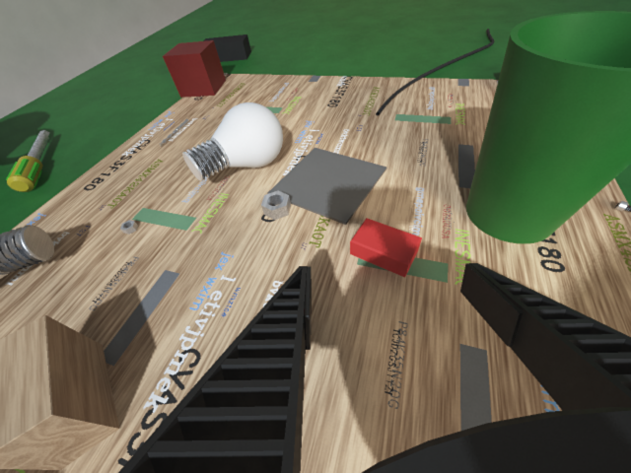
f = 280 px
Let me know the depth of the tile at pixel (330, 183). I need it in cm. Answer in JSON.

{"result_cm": 22.9}

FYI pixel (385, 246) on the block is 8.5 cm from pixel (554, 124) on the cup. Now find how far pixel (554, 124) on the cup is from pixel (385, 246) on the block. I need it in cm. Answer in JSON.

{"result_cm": 8.5}

